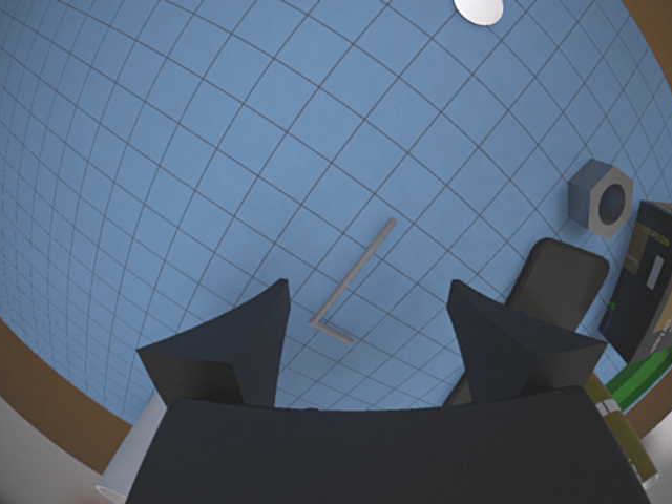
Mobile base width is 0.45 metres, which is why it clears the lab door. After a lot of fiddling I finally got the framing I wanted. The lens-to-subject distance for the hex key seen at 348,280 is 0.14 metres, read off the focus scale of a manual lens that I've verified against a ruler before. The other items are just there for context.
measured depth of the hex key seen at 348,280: 0.14 metres.
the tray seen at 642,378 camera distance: 0.19 metres.
